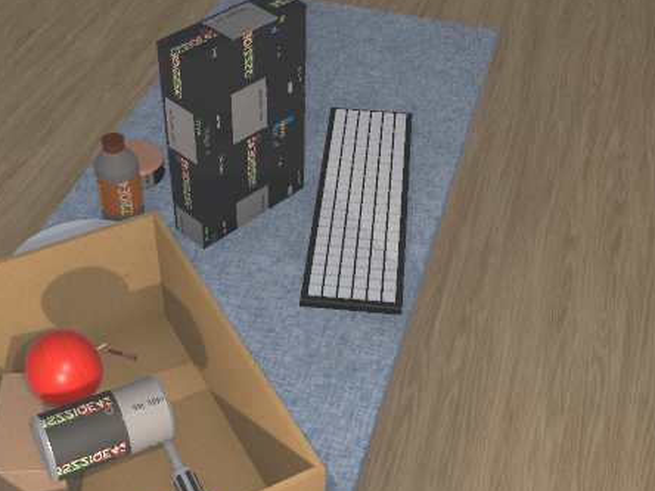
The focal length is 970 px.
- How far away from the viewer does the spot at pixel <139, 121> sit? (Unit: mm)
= 1532
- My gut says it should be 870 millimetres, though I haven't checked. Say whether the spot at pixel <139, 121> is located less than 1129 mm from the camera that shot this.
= No.
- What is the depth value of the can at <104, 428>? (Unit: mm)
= 904
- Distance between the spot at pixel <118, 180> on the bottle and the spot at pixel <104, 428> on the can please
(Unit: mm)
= 475
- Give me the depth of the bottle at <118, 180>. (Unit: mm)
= 1298
